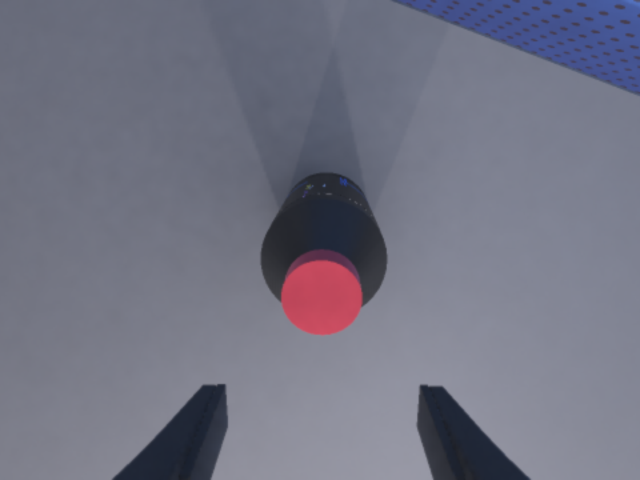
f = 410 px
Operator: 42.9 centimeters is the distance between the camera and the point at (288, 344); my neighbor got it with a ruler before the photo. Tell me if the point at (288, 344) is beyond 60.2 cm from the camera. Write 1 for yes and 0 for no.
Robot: 0
